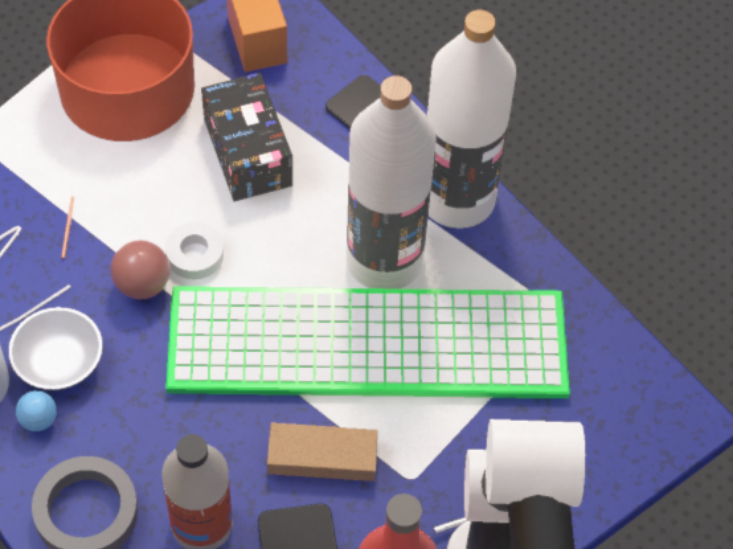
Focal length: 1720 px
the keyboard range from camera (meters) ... 1.88
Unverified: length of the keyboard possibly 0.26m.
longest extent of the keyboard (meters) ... 0.43
